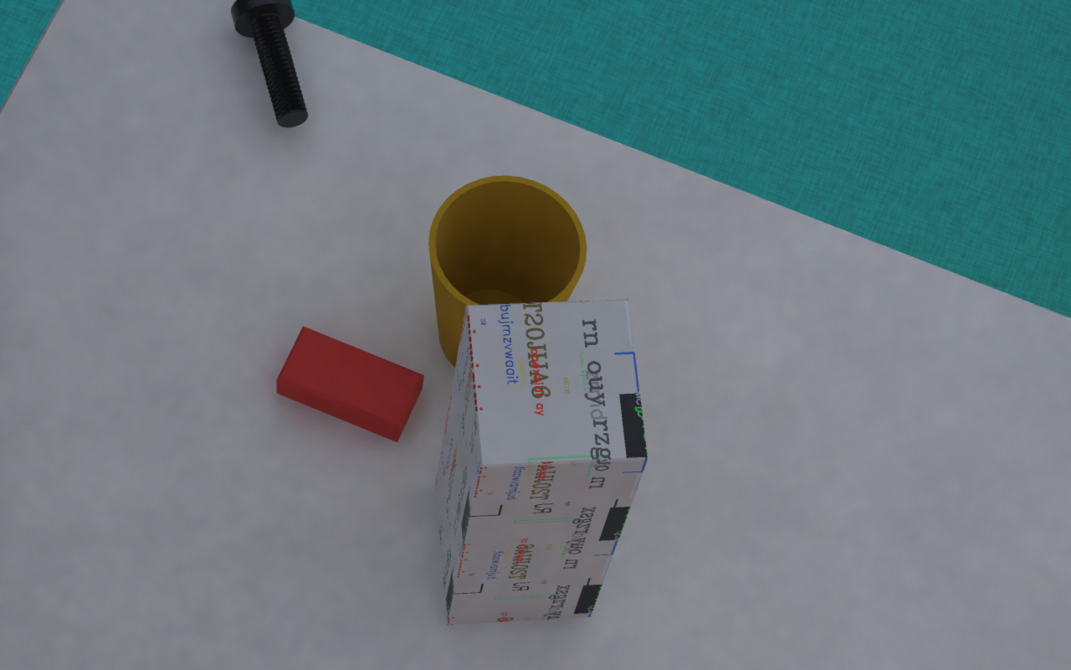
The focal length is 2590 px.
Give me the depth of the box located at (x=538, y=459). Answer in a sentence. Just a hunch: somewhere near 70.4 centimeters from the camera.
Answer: The depth of the box located at (x=538, y=459) is 100.6 centimeters.
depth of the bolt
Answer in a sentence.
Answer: The z-distance from the camera to the bolt is 126.6 centimeters.
